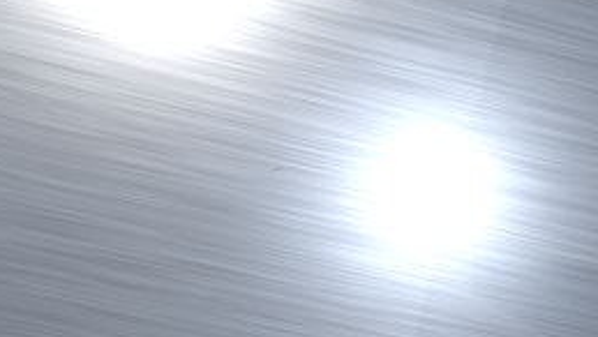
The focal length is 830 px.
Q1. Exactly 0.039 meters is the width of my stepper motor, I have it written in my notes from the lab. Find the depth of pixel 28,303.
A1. Along the camera's viewing axis, pixel 28,303 is 0.24 meters out.

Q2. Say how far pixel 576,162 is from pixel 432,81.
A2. A string stretched from pixel 576,162 to pixel 432,81 would measure 0.042 meters.

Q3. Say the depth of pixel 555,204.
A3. Along the camera's viewing axis, pixel 555,204 is 0.208 meters out.

